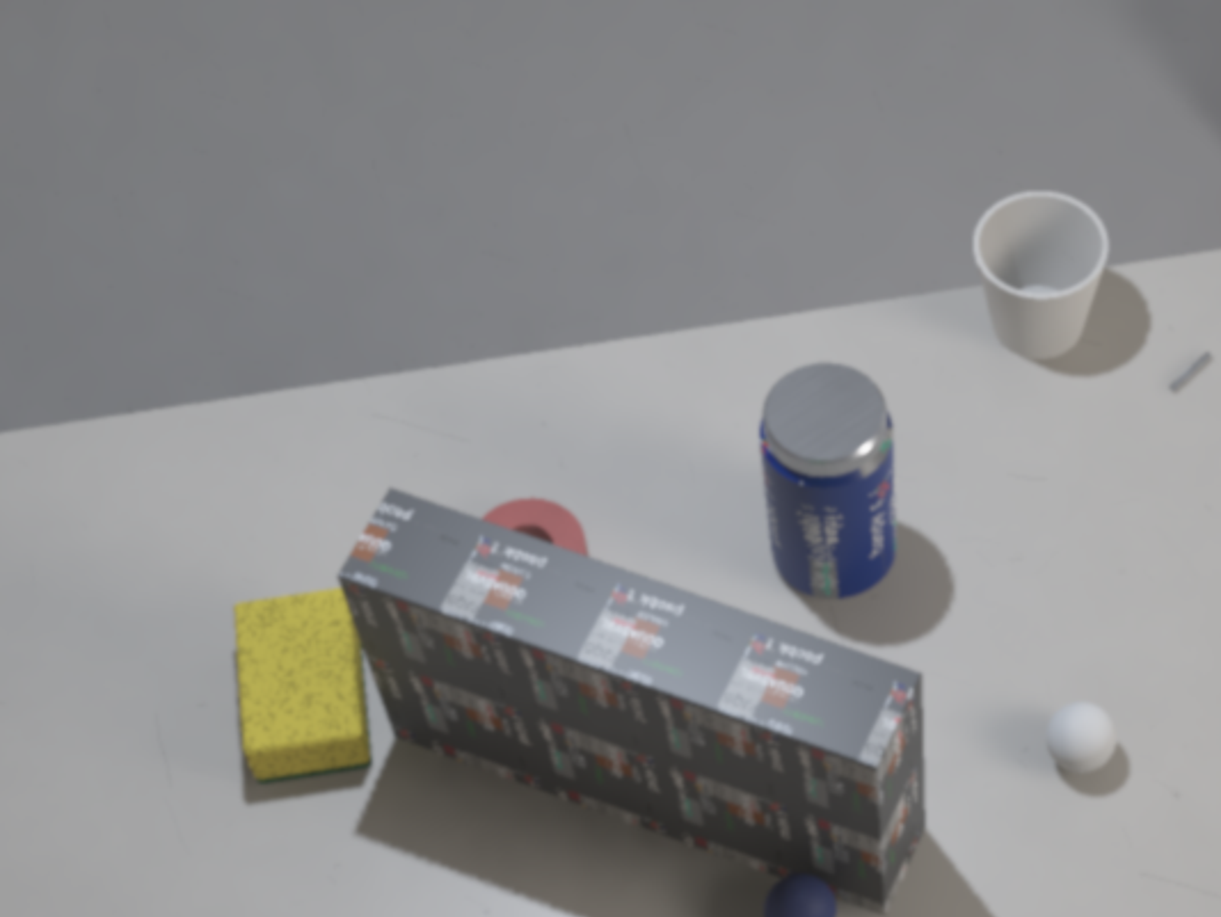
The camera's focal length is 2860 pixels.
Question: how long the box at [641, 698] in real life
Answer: 0.33m

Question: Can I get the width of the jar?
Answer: 0.07m

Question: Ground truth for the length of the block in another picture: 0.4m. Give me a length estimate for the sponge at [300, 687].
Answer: 0.11m

